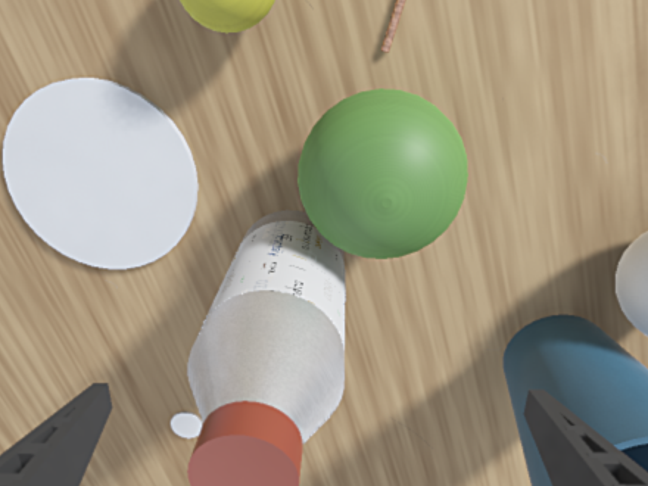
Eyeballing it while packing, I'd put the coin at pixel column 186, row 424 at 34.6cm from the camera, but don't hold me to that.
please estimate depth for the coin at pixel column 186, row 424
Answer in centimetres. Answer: 30.6
